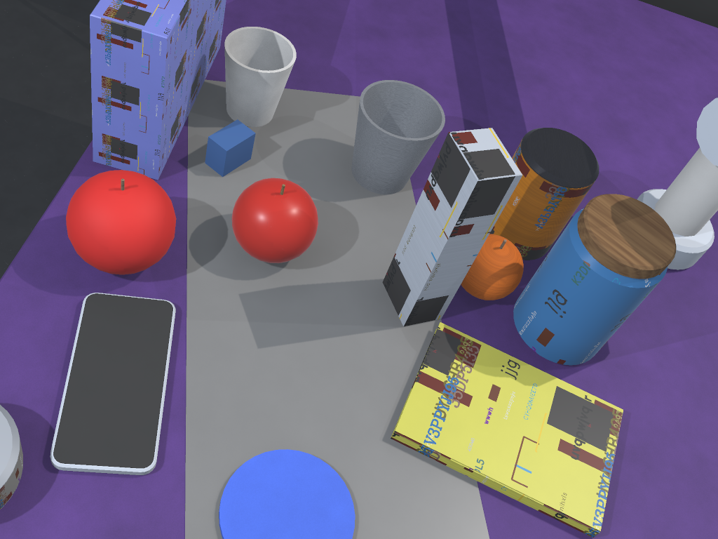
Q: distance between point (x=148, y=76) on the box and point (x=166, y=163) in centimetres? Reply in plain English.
approx 11.8 centimeters
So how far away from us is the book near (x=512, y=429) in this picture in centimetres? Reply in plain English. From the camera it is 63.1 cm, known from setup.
It's 63.1 centimeters.
